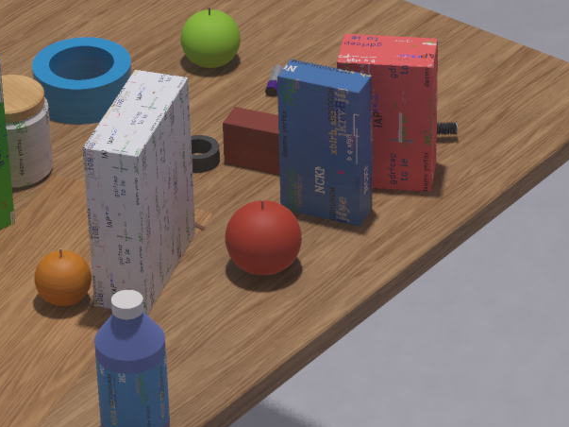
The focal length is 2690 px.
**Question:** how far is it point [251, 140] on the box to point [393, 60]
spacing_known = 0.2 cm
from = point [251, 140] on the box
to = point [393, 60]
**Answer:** That 0.2 cm doesn't fit this picture. I'd estimate 0.2 m.

